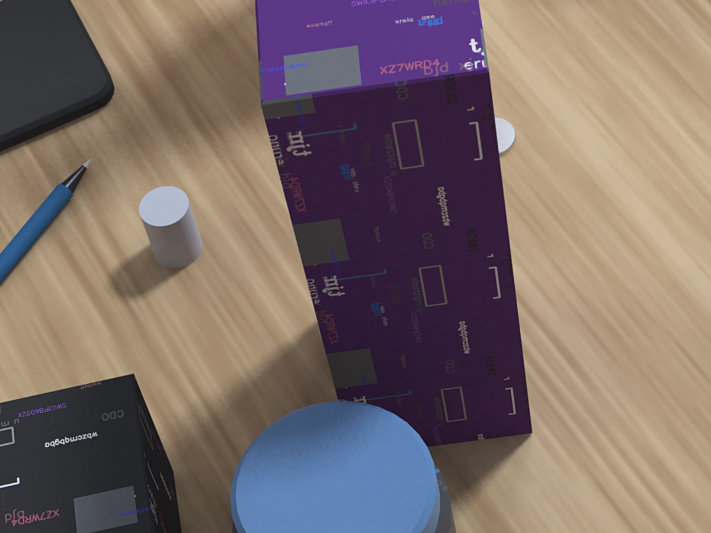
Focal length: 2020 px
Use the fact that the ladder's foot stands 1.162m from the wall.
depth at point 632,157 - 0.784m
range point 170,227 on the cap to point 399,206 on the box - 0.175m
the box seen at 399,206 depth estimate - 0.607m
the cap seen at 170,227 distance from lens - 0.761m
